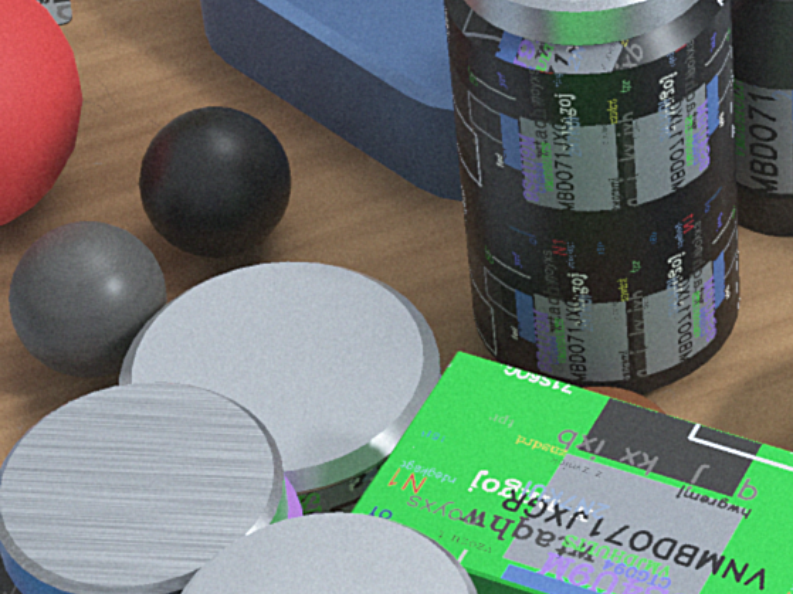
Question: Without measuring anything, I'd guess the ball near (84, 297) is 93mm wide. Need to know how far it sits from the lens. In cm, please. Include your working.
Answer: Physical size ~ 3.8 cm
Endpoints: (22, 255), (136, 332)
Apparent size = sqrt((136 - 22)**2 + (332 - 255)**2) = 138 px
Focal length ~ 3940 px
Distance from the camera = focal length * physical size / apparent size = 3940 * 3.8 / 138 = 108.5 cm
